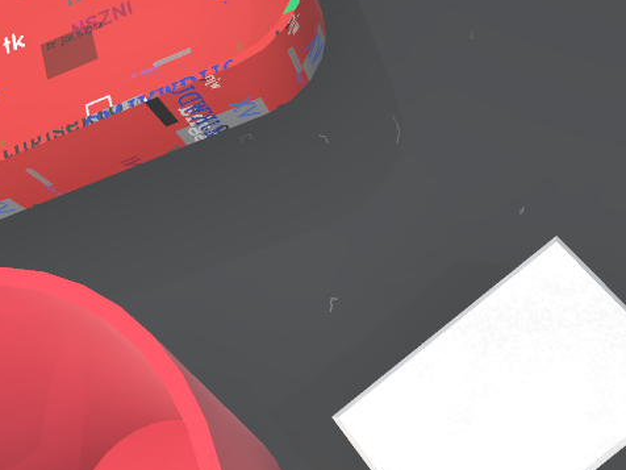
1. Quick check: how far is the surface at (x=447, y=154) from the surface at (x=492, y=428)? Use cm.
8.2
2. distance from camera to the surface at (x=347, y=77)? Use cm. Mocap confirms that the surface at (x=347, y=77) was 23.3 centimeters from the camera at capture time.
23.3
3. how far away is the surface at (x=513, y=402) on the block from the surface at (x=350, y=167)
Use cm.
8.5
